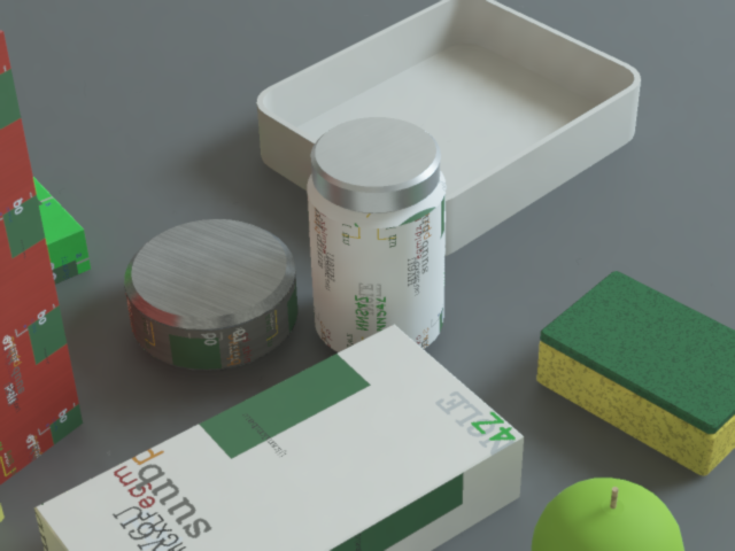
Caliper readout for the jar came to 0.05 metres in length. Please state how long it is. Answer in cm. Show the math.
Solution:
Real span = 5.0 cm (given)
No estimate is needed, so the answer is 5.0 cm.
